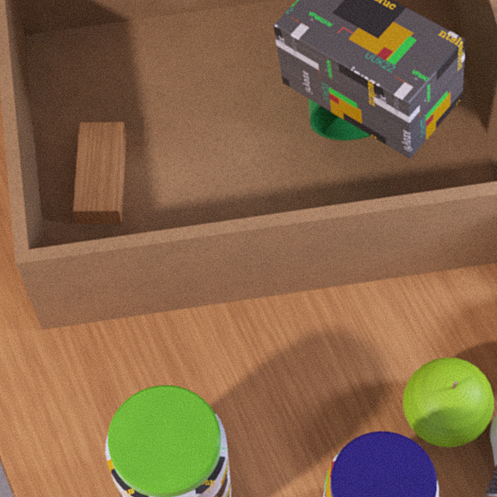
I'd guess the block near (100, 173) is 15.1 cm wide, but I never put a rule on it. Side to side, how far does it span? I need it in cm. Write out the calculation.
Depth ≈ 106.6 cm
Opposite edges: (75, 171), (123, 174)
Span in pixels = √((123 − 75)² + (174 − 171)²) = 48 px
Focal length ≈ 1280 px
Actual span = depth × span in pixels ÷ focal length = 106.6 × 48 ÷ 1280 = 4.0 cm
